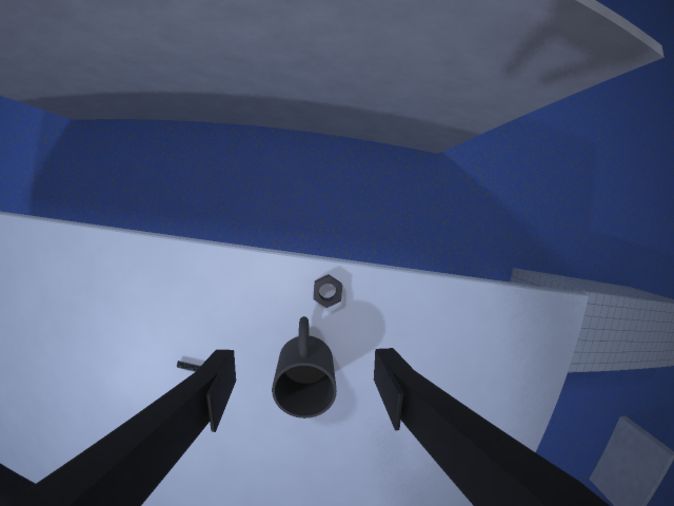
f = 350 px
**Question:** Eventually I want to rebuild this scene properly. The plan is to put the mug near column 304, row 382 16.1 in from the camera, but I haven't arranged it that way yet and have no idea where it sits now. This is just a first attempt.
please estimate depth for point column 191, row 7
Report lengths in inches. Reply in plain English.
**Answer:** Roughly 16.3 in.

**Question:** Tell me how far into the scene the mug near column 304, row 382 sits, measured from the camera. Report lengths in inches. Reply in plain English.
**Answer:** The depth is 16.6 in.

